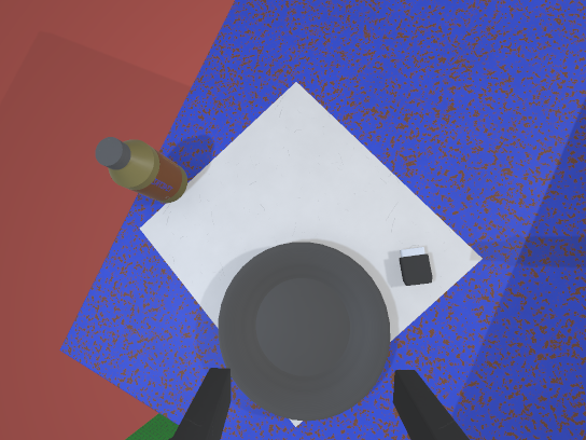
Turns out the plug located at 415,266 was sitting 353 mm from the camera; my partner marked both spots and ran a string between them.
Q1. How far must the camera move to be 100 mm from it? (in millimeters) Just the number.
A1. 253

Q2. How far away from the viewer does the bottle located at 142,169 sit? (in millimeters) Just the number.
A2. 337

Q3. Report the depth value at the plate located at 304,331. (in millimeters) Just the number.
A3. 364

